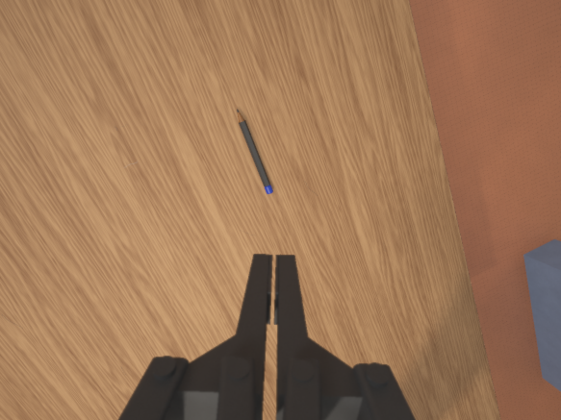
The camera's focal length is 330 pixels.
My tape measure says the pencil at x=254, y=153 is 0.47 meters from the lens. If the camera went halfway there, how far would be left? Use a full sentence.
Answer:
That comes to 0.235 meters.
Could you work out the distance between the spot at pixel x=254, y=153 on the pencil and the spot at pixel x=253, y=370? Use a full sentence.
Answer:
Between the spot at pixel x=254, y=153 on the pencil and the spot at pixel x=253, y=370, the distance is 0.4 meters.
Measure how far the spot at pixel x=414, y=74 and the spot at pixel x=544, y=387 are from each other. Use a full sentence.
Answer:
Going straight from the spot at pixel x=414, y=74 to the spot at pixel x=544, y=387 covers 2.93 meters.
